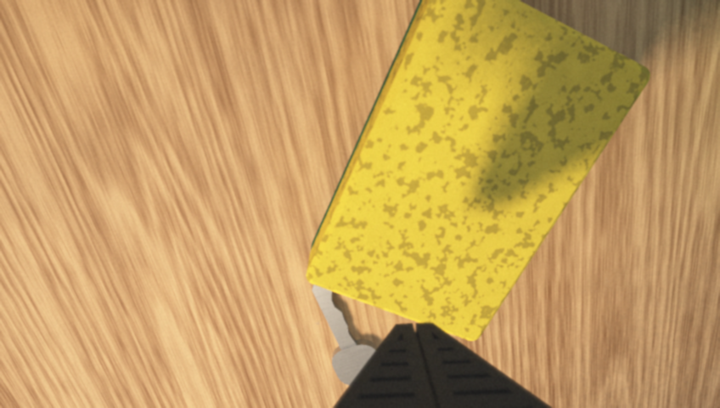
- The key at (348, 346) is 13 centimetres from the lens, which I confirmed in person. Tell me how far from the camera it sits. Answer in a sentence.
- That's given as 13 centimetres.
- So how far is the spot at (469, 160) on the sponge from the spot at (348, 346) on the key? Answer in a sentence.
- It comes to 7 centimetres.
